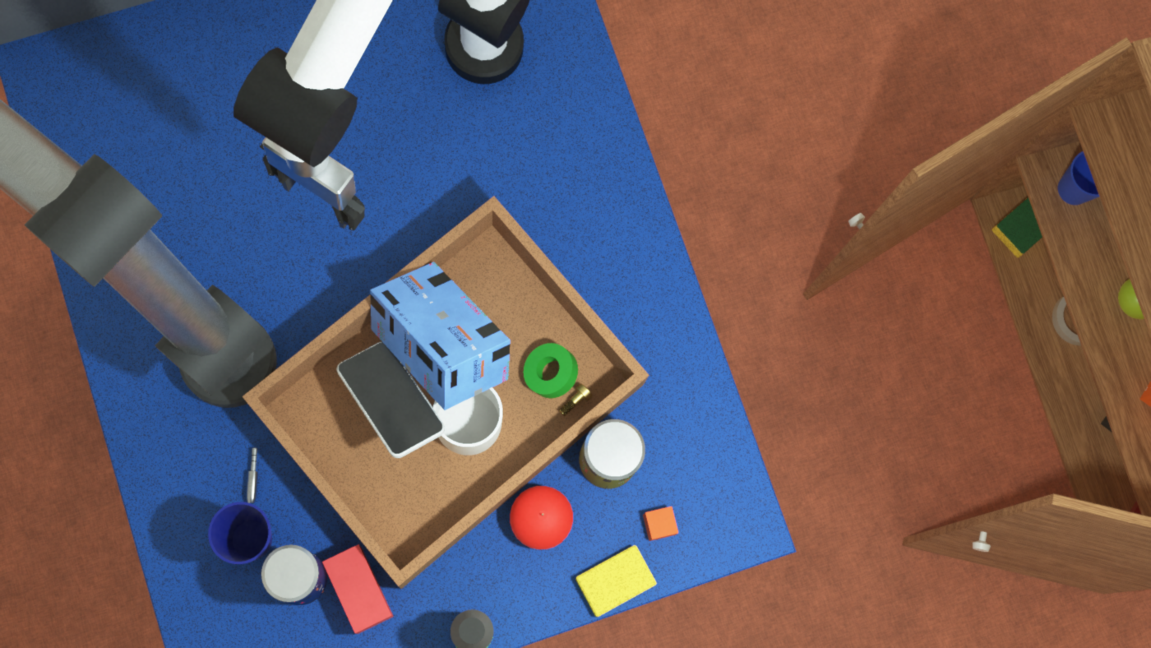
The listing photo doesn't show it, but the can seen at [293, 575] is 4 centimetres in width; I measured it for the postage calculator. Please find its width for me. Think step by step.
Physical size = 4.0 cm (from the question)
So the width is 4.0 cm.
